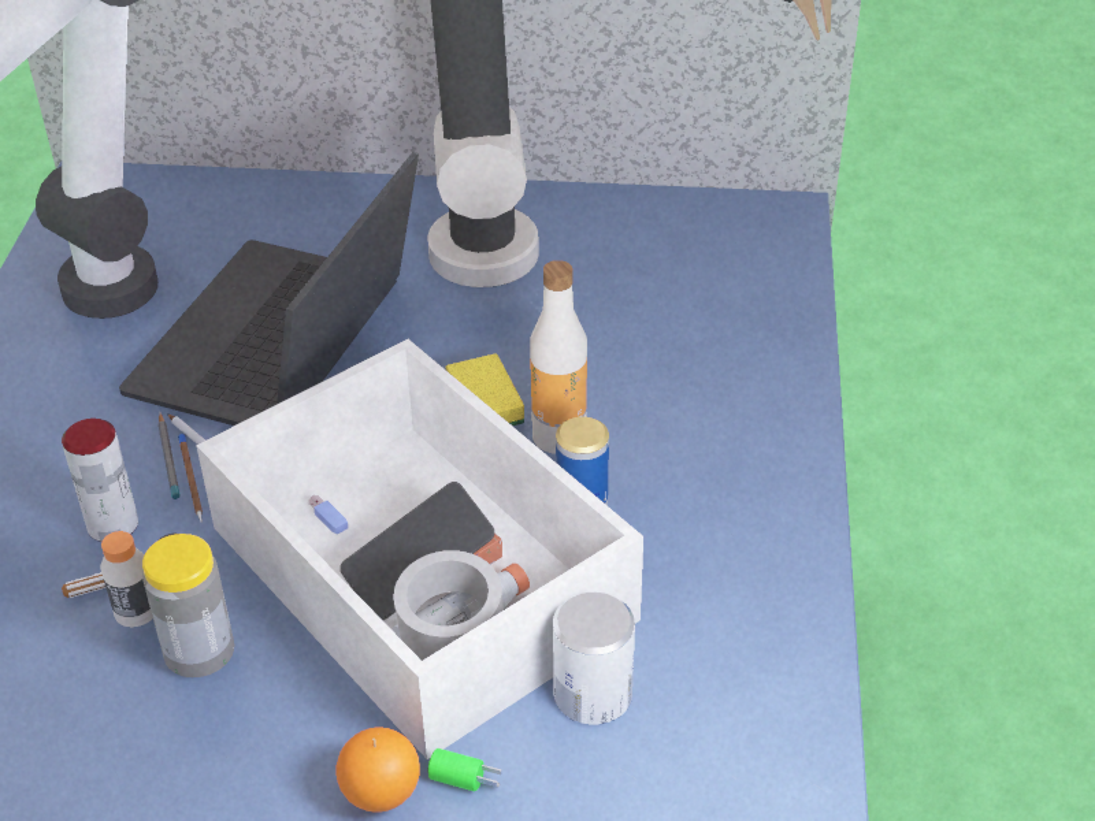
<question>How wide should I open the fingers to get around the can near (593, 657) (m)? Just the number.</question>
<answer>0.07</answer>
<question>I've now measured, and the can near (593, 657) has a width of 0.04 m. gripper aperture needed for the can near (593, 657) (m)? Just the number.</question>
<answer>0.04</answer>
